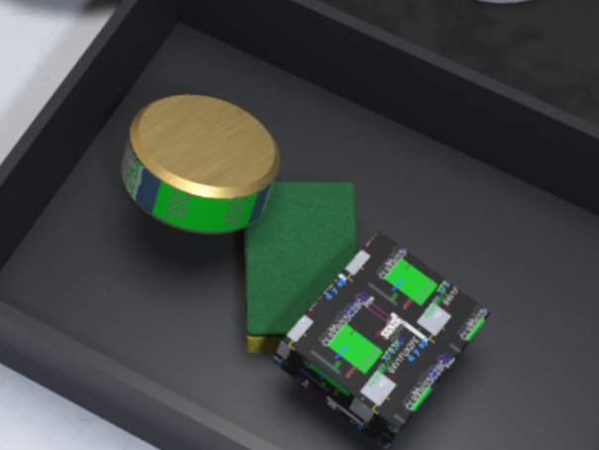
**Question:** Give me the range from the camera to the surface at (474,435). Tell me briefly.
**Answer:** About 79.2 cm.

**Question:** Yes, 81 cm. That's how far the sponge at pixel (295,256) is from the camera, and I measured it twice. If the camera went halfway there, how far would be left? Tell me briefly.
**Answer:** That would be 40.5 cm.

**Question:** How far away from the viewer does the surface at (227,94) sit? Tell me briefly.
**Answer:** The depth is 89.4 cm.

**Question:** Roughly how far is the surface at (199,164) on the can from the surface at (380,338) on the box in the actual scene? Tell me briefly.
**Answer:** 13.5 cm

